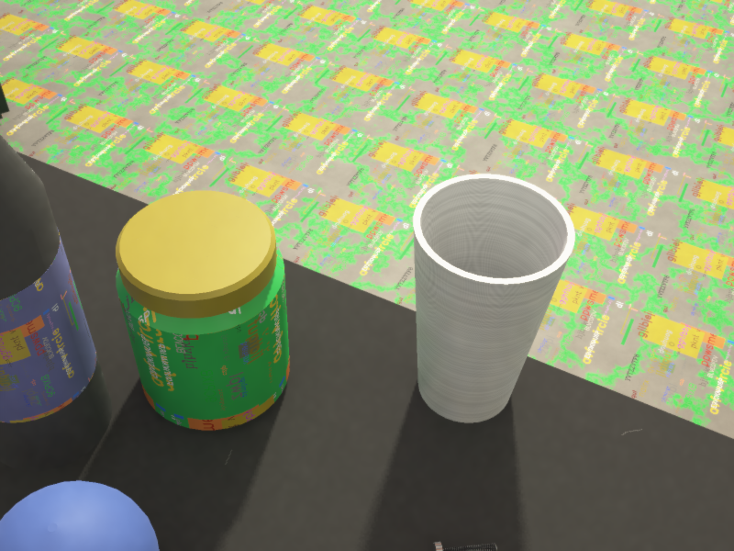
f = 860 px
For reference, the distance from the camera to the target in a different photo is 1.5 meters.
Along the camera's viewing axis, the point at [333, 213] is 1.691 meters out.
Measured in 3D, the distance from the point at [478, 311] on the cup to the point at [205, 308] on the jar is 0.114 meters.
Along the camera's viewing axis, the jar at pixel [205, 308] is 0.356 meters out.
